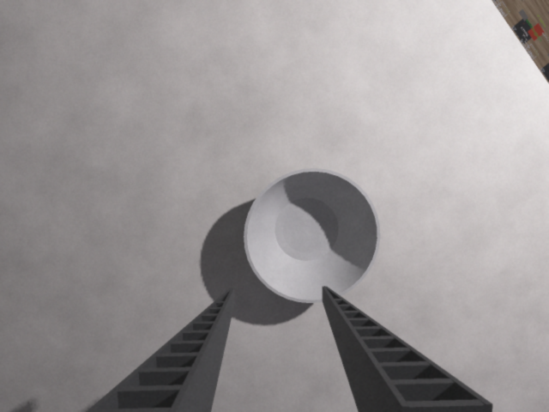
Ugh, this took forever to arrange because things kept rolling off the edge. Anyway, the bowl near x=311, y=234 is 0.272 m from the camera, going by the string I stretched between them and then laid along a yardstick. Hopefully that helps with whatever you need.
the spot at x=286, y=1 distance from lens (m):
0.252
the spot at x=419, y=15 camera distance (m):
0.257
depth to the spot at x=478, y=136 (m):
0.27
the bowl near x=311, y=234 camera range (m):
0.272
